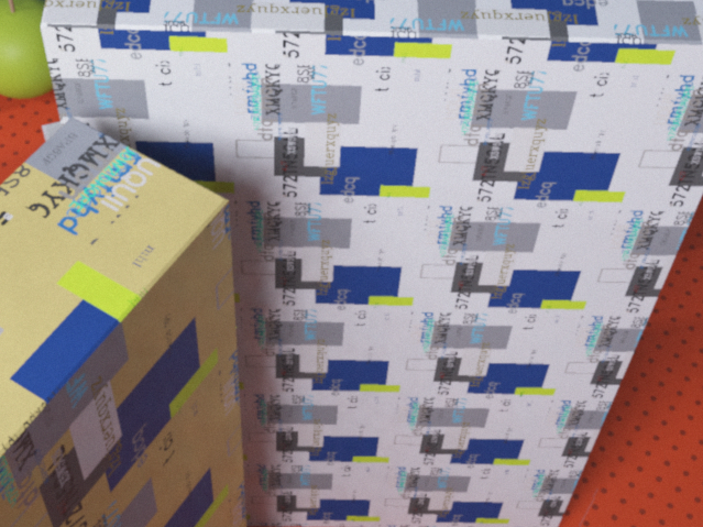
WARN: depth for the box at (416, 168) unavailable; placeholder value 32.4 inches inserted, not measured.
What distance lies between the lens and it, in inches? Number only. 14.9
